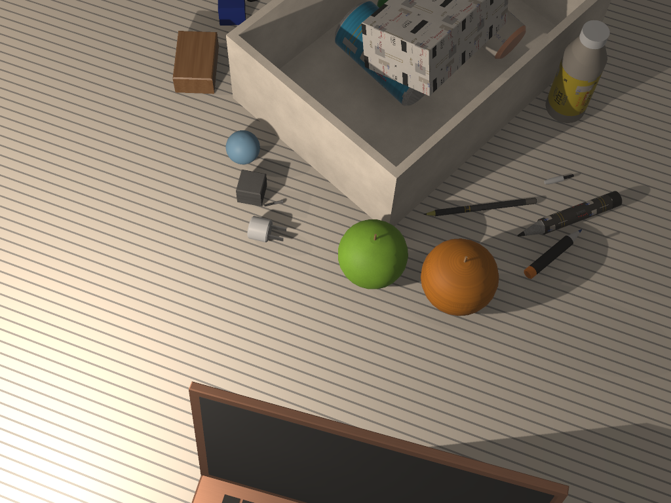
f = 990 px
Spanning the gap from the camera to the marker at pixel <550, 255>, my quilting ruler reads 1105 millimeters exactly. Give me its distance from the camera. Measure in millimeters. 1105 millimeters
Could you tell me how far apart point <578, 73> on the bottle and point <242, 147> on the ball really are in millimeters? 391 millimeters
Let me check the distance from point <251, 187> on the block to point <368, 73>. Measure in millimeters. 205 millimeters
